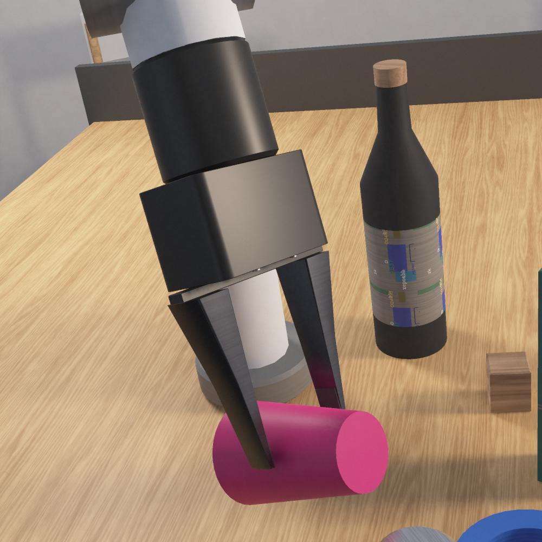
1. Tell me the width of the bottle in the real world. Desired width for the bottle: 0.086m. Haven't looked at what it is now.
0.074m
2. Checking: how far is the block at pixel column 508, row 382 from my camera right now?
0.795m
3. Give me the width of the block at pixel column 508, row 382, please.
0.039m
